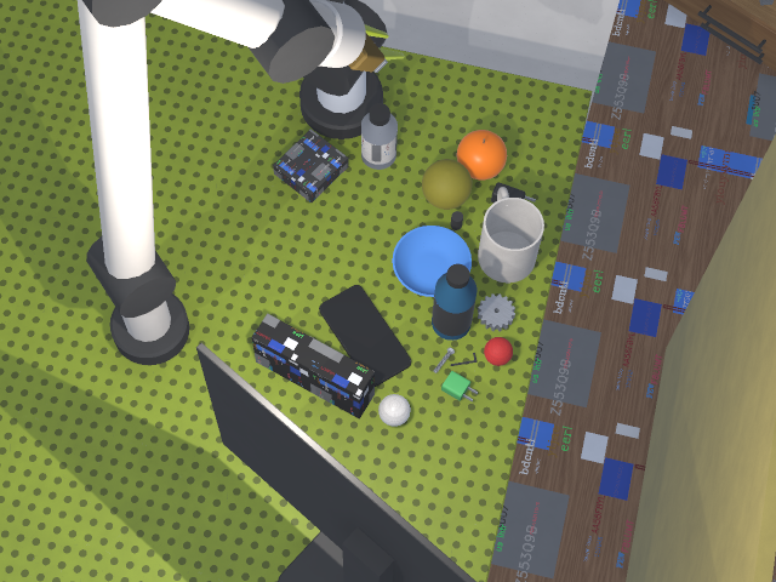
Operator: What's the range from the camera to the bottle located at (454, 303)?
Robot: 6.1 ft
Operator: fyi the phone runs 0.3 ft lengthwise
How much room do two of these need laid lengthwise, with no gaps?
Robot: 0.6 ft
